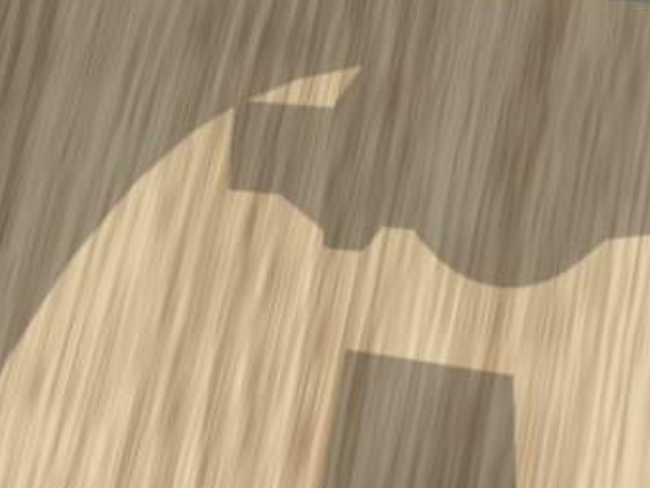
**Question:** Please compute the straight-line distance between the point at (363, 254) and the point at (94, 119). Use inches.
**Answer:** Around 3.5 inches, point to point.

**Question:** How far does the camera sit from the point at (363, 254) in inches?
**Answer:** Somewhere near 10.8 inches.

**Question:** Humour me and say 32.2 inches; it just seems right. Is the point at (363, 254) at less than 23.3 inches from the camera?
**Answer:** yes

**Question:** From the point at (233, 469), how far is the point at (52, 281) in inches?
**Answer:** 2.9 inches

